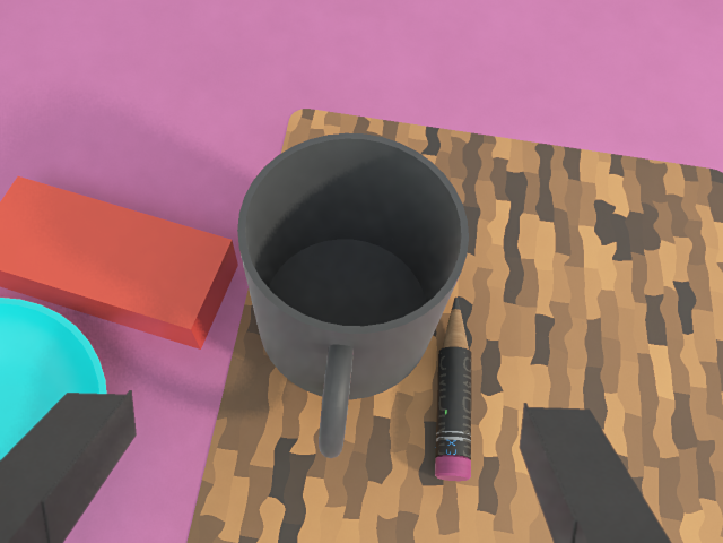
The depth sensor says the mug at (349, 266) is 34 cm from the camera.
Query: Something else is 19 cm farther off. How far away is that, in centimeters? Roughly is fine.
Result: 53 cm
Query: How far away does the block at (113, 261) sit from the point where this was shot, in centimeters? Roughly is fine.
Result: Approx. 31 cm
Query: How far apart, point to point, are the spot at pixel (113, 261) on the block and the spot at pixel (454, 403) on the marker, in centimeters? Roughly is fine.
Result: Approx. 18 cm
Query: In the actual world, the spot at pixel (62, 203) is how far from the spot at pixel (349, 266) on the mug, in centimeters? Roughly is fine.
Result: Approx. 15 cm
